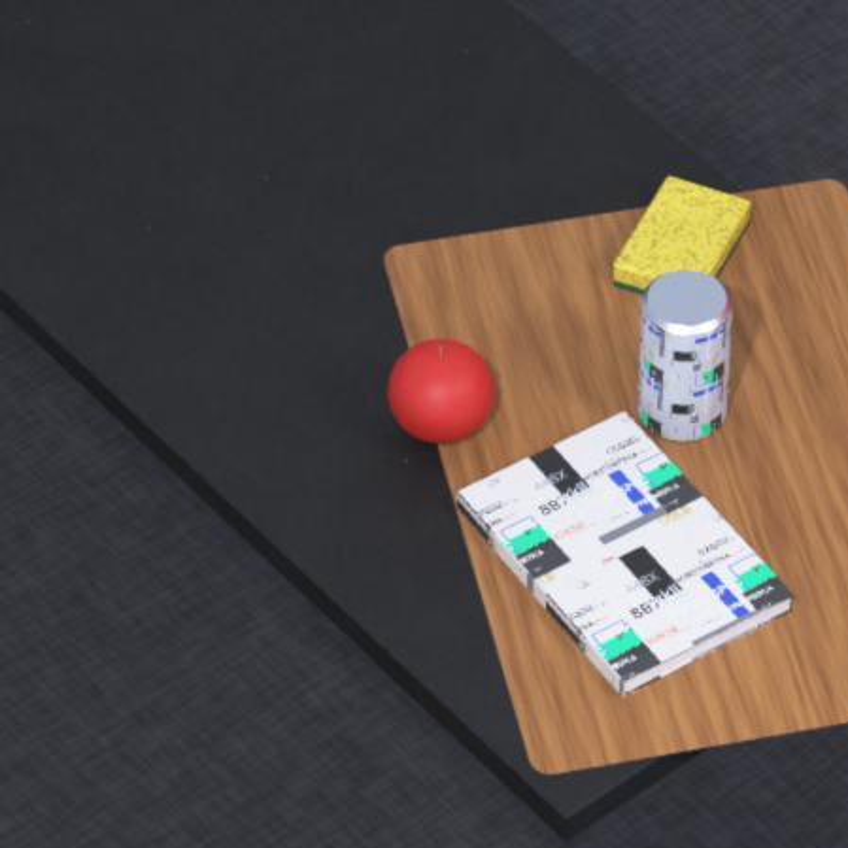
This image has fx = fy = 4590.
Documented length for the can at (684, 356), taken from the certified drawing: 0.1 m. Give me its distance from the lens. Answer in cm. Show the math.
Actual span: about 10.0 cm (your figure)
Edge pixels: (682, 441), (687, 271)
Apparent span = sqrt((687 - 682)^2 + (441 - 271)^2) = 170 px
Distance from the camera = focal length * actual span / apparent span = 4590 * 10.0 / 170 = 270.0 cm
